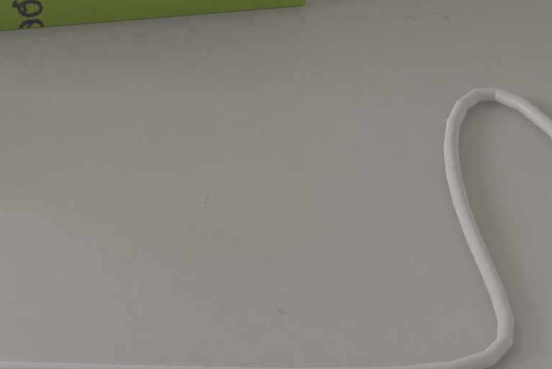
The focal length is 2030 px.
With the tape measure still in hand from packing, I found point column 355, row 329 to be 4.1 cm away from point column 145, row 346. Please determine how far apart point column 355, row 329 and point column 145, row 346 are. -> 4.1 cm
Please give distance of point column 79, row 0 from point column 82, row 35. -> 0.8 cm
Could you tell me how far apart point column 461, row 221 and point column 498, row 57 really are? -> 7 cm
